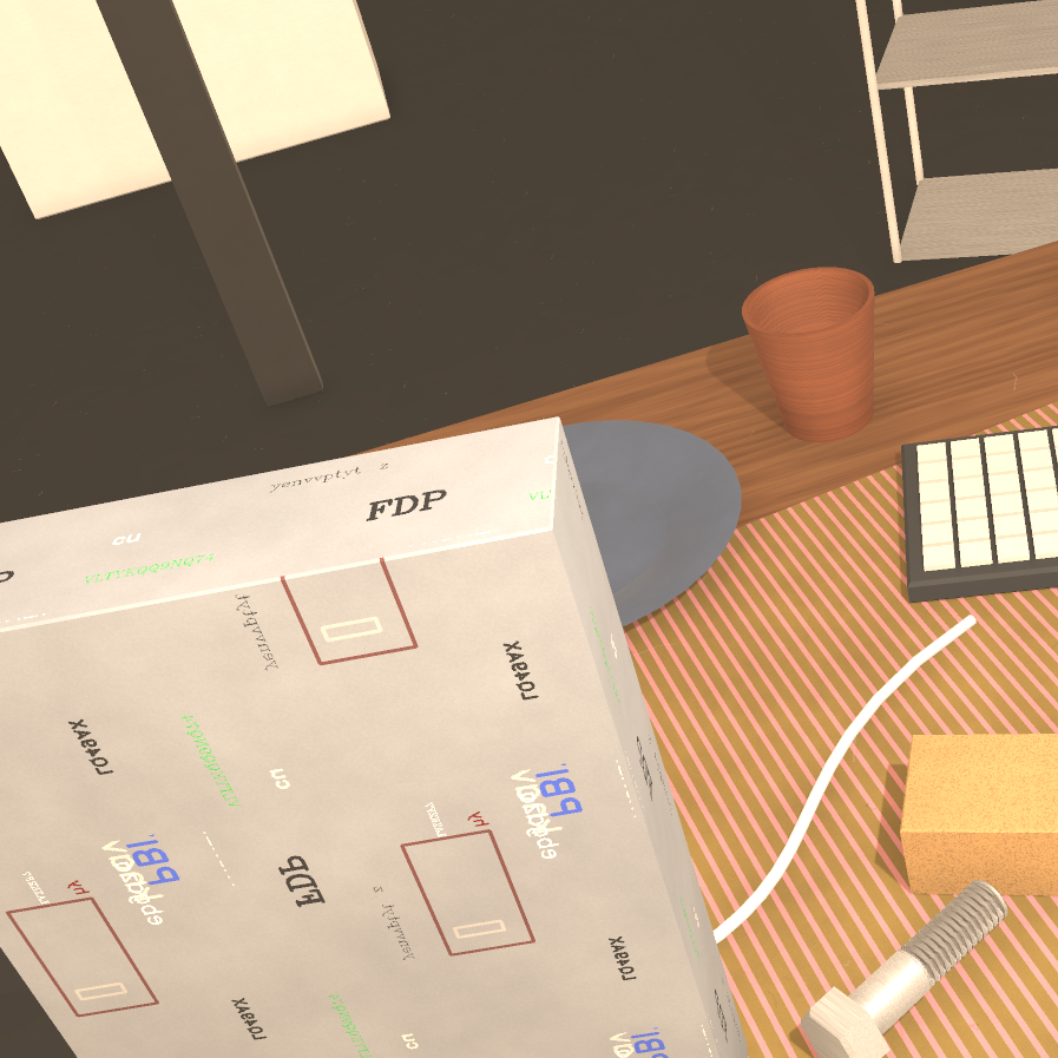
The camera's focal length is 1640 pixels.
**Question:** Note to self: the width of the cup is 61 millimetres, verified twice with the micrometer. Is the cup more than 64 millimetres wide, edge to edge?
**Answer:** No

